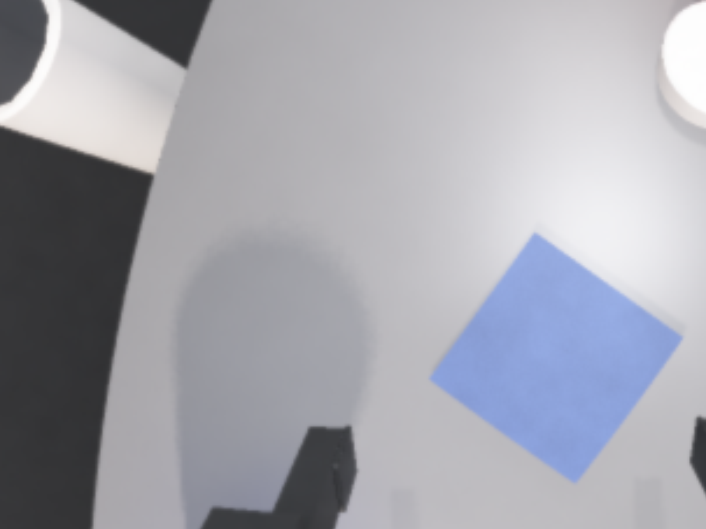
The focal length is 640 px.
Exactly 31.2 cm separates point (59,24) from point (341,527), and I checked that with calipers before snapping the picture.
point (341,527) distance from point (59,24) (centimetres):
31.2
